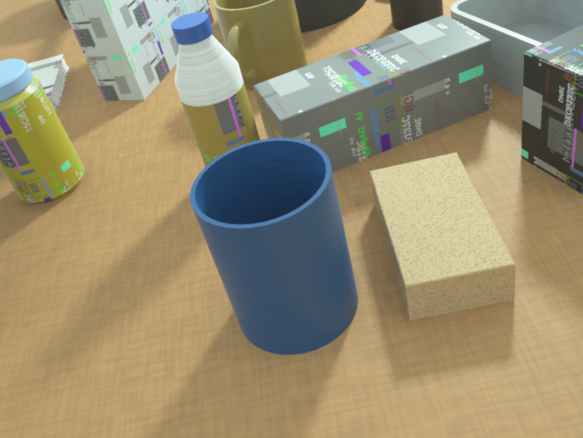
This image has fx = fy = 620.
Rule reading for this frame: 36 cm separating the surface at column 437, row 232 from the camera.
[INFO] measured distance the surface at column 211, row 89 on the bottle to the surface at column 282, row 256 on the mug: 17 cm
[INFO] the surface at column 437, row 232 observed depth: 36 cm
